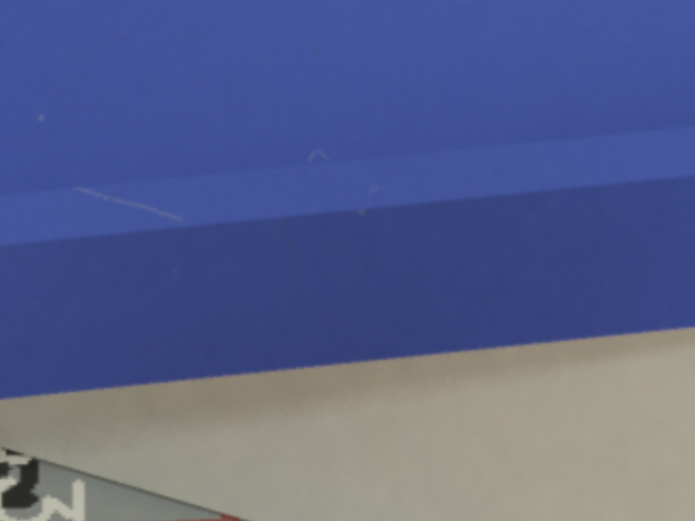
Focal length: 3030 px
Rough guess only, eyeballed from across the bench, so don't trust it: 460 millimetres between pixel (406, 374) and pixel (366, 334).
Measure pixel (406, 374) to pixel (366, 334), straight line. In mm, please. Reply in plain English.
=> Approximately 39 millimetres.
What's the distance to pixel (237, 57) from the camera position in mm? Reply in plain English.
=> Its depth is about 249 millimetres.
